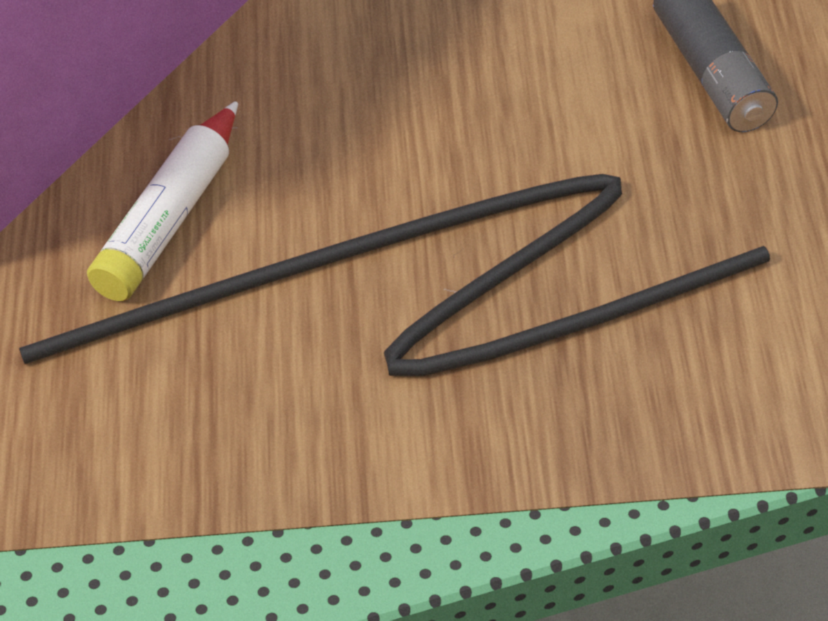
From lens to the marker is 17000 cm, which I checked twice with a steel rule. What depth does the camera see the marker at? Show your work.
17000 cm can't be right, so I'll go by the picture.
Real span ≈ 1.7 cm
Edges: (149, 184), (188, 212)
Span in pixels = √((188 − 149)² + (212 − 184)²) = 48 px
Focal length ≈ 2060 px
Depth = focal length × real span ÷ span in pixels = 2060 × 1.7 ÷ 48 = 73.0 cm
